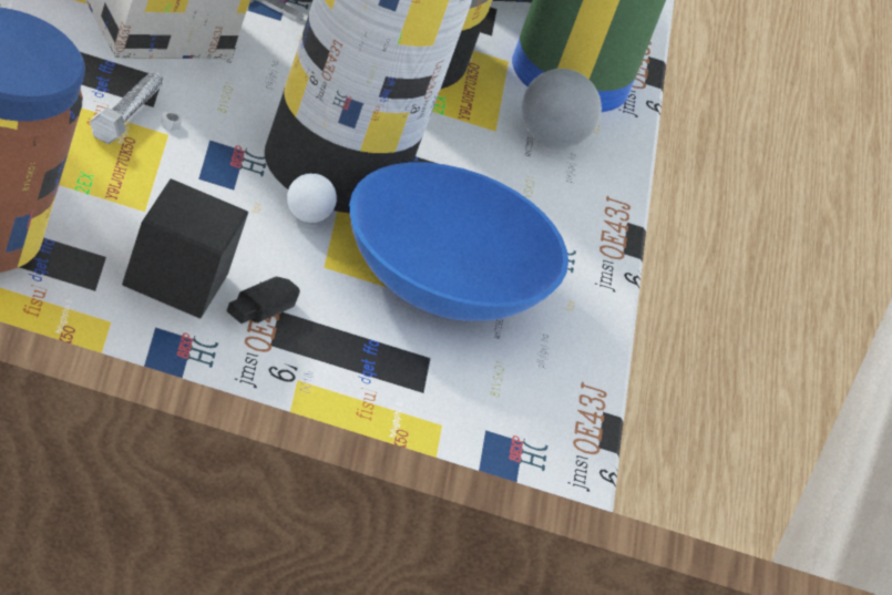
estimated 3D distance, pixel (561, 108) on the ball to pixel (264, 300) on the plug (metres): 0.25
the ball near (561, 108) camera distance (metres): 2.12
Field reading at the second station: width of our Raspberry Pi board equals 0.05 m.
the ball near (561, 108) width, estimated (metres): 0.04
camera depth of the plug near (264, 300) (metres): 1.96
